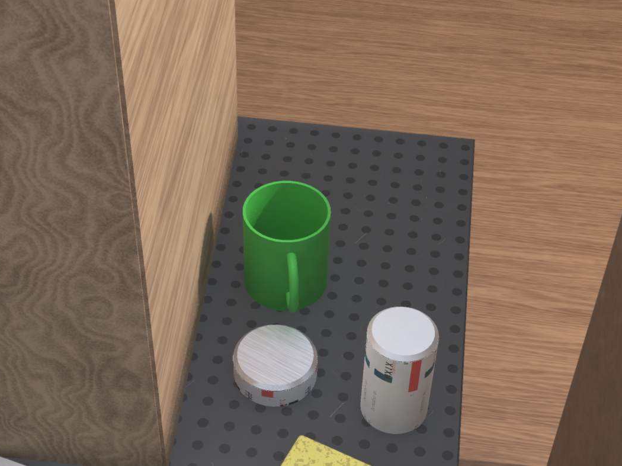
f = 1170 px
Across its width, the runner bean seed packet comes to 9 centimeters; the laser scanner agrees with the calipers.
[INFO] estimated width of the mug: 9 centimeters
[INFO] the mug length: 14 centimeters
